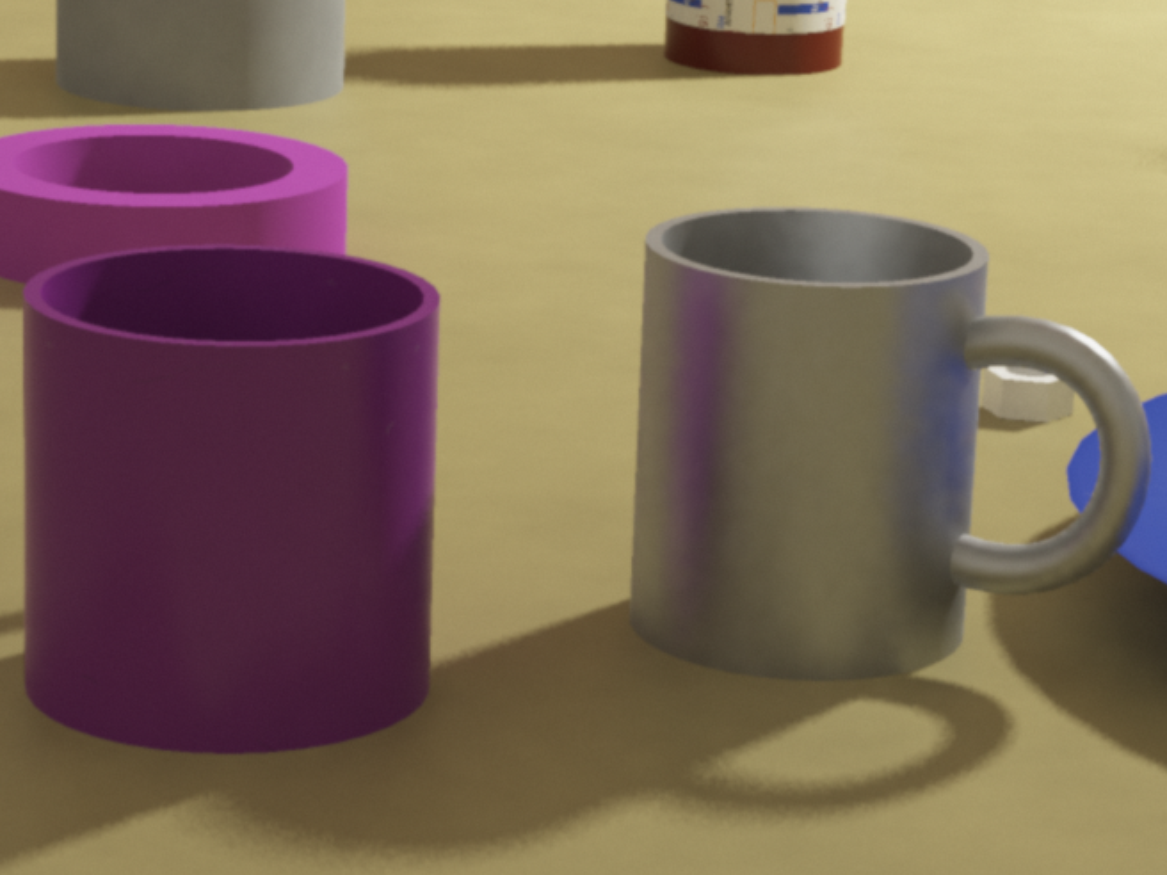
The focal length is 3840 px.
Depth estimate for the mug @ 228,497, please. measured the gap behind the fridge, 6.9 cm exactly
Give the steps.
Real size ≈ 7.4 cm
Edge pixels: (24, 499), (433, 499)
Size in pixels = 433 - 24 = 409 px
Distance = focal length * real size / size in pixels = 3840 * 7.4 / 409 = 69.5 cm
